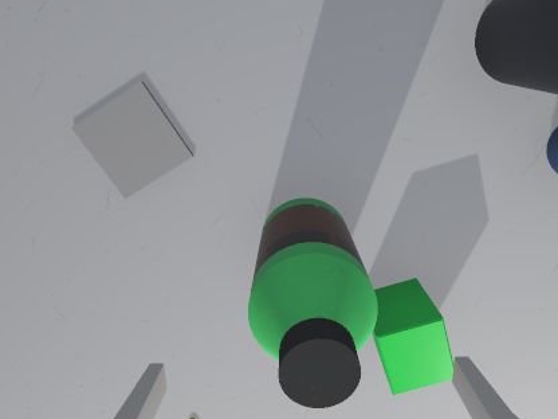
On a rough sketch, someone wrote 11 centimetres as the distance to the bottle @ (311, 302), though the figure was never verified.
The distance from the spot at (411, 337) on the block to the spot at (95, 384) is 23.6 centimetres.
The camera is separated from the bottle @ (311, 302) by 15.5 centimetres.
